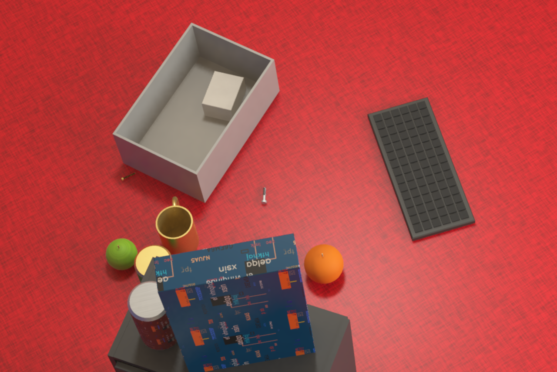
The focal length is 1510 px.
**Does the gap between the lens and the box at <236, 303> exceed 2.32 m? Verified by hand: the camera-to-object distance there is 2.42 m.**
Yes.

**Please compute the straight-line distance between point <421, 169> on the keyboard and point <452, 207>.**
Around 0.12 m.

